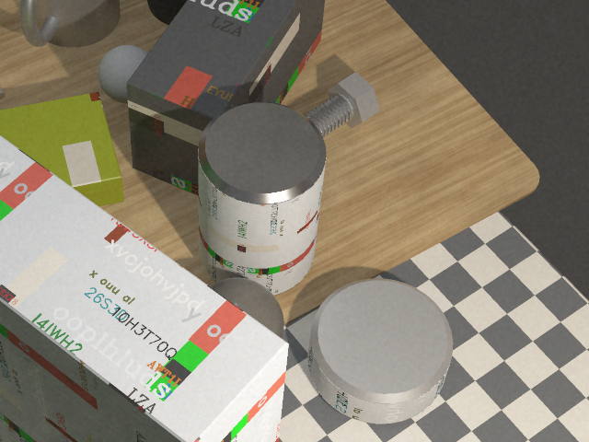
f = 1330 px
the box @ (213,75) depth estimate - 81.8cm
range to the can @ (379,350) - 78cm
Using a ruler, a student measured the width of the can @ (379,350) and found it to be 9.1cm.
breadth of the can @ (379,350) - 9.1cm
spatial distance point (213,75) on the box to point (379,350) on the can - 21.4cm
